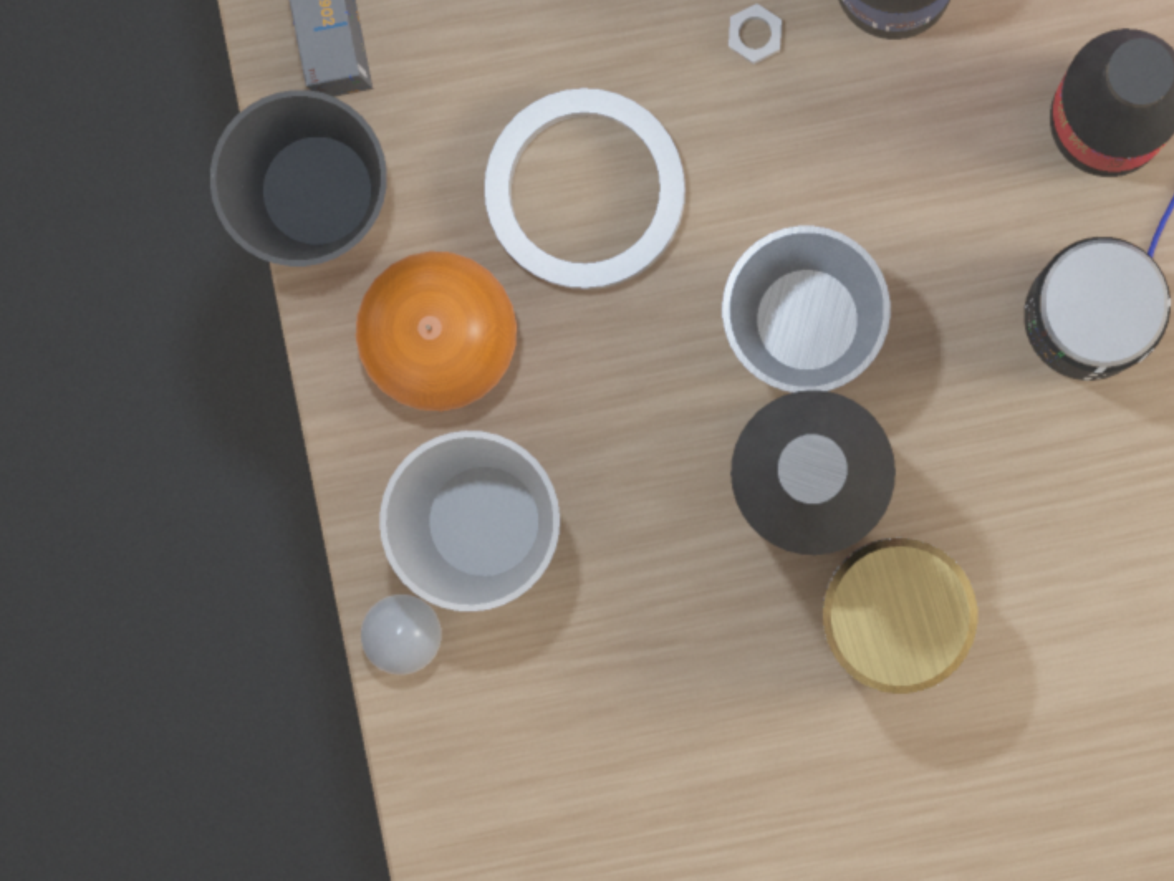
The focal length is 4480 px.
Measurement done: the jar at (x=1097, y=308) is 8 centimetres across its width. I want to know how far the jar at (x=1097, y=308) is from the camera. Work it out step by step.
Real size = 8.0 cm, as given
Opposite edges: (1044, 362), (1150, 257)
Size in pixels = sqrt((1150 - 1044)^2 + (362 - 257)^2) = 149 px
Depth = focal length * real size / size in pixels = 4480 * 8.0 / 149 = 240.5 cm
